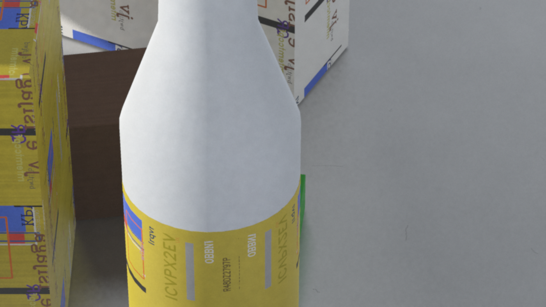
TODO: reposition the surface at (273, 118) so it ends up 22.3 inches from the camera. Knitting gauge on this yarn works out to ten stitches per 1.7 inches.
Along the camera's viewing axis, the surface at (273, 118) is 26.4 inches out.
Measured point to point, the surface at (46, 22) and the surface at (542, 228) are 9.4 inches apart.
